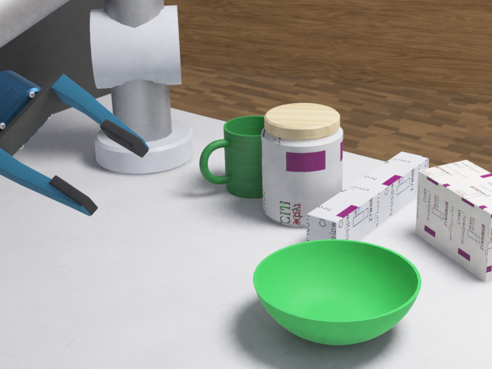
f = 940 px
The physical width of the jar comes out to 8.7 cm.
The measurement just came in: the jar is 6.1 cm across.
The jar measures 6.1 cm across.
